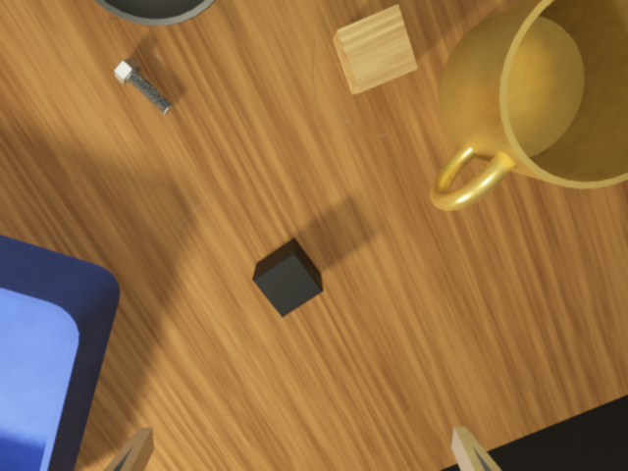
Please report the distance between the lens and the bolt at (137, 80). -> Its depth is about 238 mm.
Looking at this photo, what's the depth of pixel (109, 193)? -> About 264 mm.
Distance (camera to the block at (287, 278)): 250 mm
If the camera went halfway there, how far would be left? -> That comes to 125 mm.
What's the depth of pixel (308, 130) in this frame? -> 256 mm.
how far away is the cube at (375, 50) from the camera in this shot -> The depth is 216 mm.
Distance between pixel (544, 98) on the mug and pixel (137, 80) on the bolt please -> Straight line: 231 mm.
